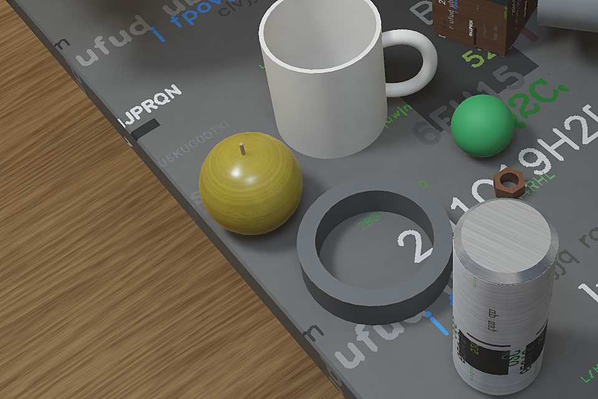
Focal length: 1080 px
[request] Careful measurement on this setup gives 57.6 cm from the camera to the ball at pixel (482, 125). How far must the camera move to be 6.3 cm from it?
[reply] It works out to 51.3 cm.
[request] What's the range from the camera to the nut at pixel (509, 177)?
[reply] 58.7 cm from the camera.
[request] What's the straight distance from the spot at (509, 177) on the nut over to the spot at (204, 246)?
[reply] It comes to 95 cm.
